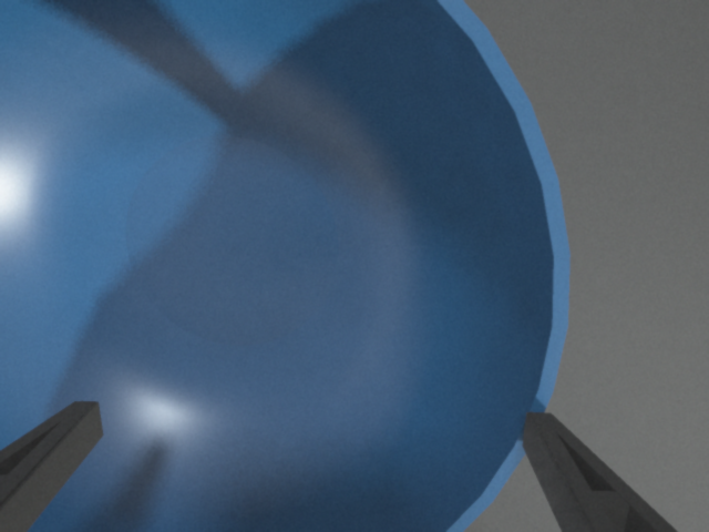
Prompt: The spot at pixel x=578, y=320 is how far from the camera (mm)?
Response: 164 mm.

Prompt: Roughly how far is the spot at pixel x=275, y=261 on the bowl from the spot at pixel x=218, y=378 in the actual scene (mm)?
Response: 45 mm.

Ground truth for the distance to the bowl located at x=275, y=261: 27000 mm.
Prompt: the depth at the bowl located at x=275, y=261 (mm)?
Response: It looks closer to 161 mm, so I'd double-check that 27000 mm.

